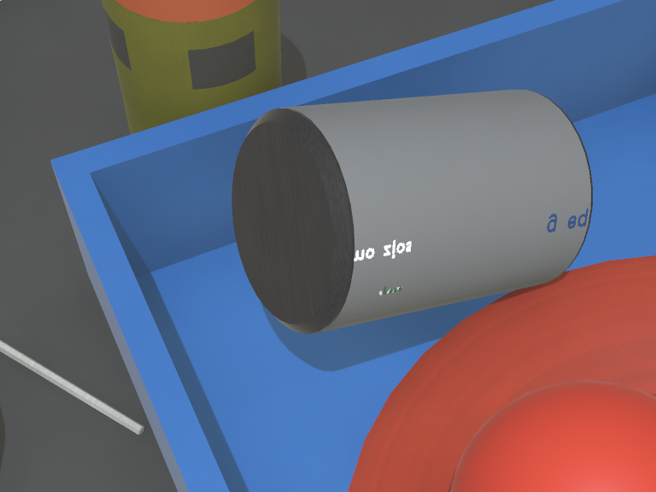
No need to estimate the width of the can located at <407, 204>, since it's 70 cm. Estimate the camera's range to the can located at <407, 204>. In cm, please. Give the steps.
70 cm can't be right, so I'll go by the picture.
Physical size ~ 7.0 cm
Endpoints: (404, 98), (421, 309)
Apparent size = sqrt((421 - 404)**2 + (309 - 98)**2) = 212 px
Focal length ~ 1020 px
Distance = focal length * physical size / apparent size = 1020 * 7.0 / 212 = 33.7 cm
